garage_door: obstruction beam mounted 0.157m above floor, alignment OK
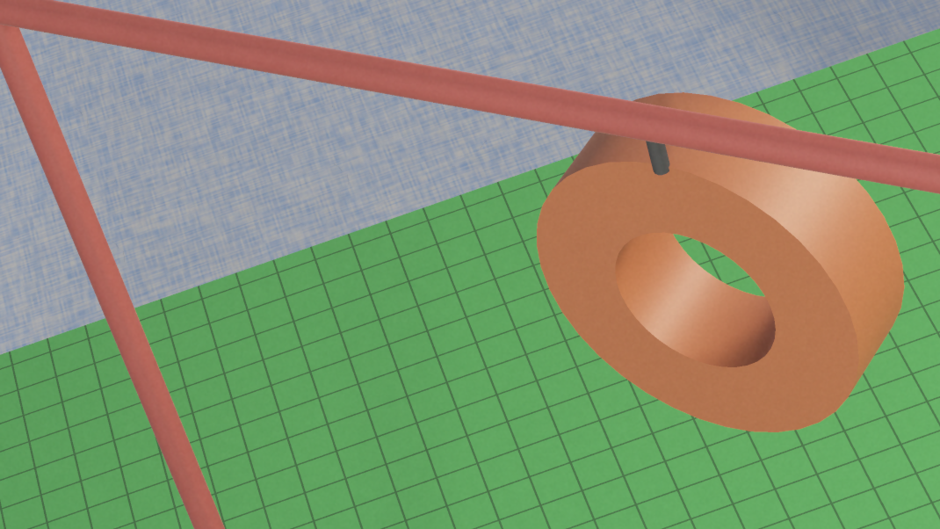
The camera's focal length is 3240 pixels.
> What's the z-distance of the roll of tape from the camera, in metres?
0.593m
